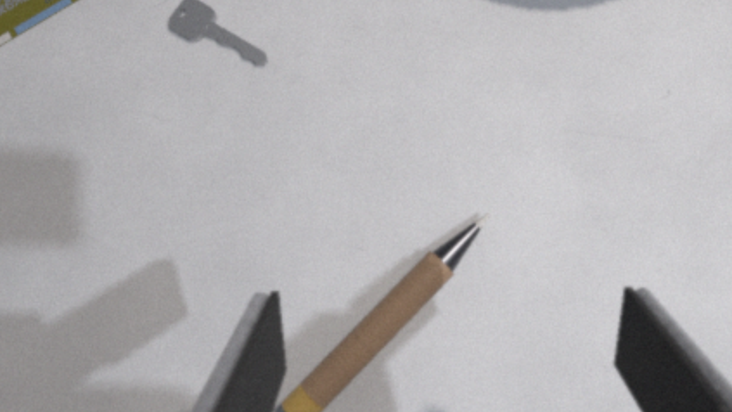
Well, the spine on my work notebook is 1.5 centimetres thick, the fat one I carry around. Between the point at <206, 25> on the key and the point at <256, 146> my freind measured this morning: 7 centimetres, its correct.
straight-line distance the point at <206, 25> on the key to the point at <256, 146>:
7 centimetres
